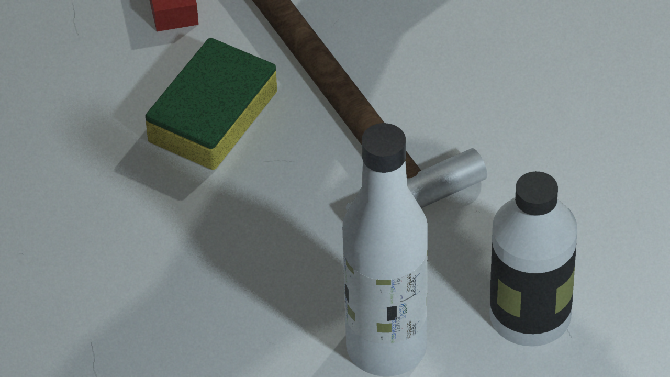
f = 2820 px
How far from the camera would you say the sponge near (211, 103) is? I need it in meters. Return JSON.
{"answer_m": 2.21}
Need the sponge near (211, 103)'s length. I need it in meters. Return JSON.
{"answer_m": 0.1}
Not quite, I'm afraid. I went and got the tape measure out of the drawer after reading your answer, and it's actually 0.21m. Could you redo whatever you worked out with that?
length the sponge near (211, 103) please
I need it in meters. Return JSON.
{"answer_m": 0.21}
